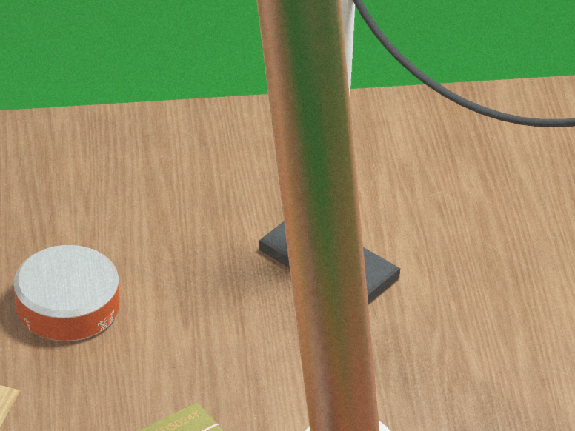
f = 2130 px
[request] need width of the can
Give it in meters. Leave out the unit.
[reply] 0.08
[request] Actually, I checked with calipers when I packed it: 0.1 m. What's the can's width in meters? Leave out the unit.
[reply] 0.1
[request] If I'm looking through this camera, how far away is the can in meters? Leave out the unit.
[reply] 2.05
